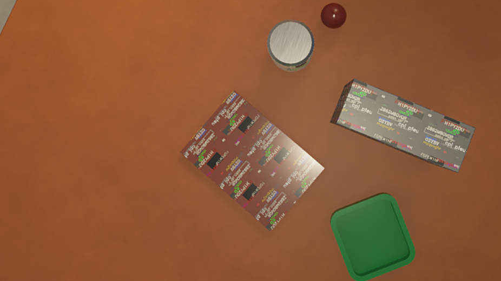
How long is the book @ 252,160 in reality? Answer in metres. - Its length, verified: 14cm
0.14 m

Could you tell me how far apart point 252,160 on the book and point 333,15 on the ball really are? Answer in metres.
About 0.194 m

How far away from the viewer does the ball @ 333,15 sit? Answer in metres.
About 0.842 m

